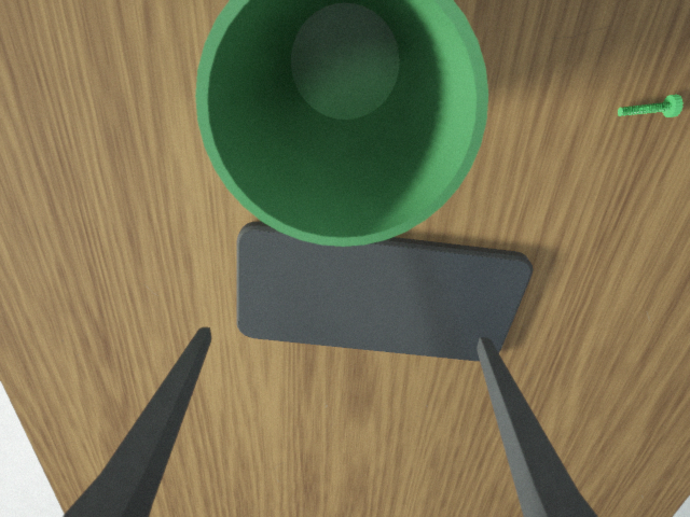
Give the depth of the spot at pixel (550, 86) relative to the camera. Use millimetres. Around 203 millimetres.
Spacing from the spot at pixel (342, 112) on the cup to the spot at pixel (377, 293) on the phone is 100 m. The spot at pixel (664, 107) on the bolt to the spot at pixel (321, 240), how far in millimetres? Around 173 millimetres.
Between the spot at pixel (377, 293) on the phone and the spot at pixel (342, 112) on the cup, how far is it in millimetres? It looks closer to 100 millimetres, so I'd double-check that 100 m.
